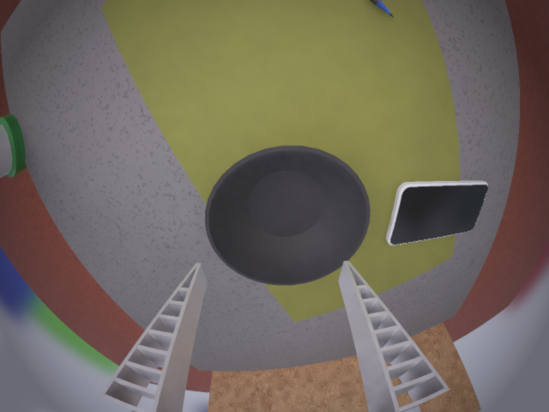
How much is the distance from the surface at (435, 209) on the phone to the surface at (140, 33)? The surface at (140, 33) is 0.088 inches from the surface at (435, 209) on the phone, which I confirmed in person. I think there's been a mix-up: it looks like 12.7 inches, not 0.088 inches.
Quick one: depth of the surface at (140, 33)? Estimated at 4.4 inches.
